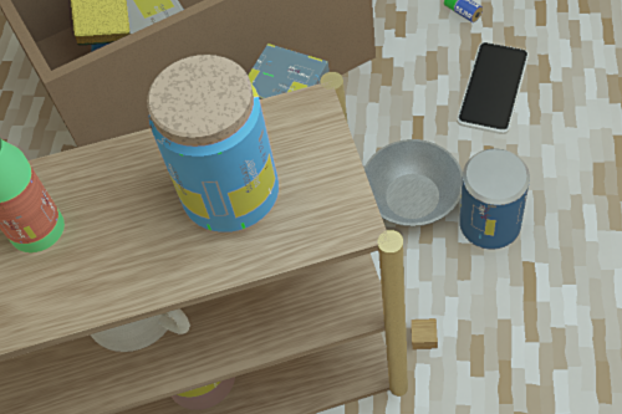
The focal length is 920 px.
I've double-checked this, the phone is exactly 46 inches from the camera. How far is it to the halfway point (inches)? 23 inches
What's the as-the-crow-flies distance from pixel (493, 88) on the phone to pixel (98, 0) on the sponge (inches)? Approximately 19.2 inches
